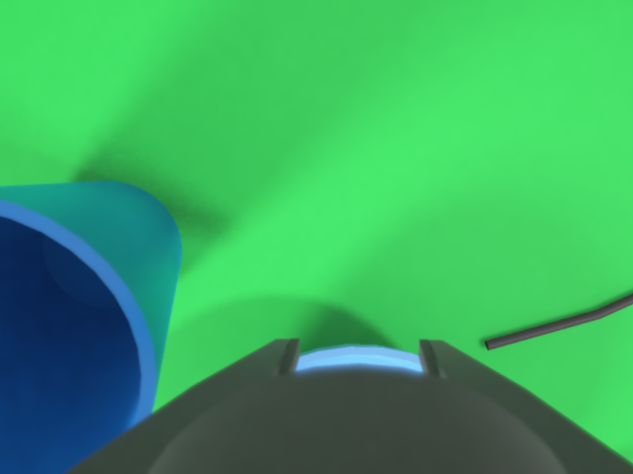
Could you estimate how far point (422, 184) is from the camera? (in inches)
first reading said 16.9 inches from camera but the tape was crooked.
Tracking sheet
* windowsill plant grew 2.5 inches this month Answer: 8.8
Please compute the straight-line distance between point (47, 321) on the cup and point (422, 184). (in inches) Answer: 5.8
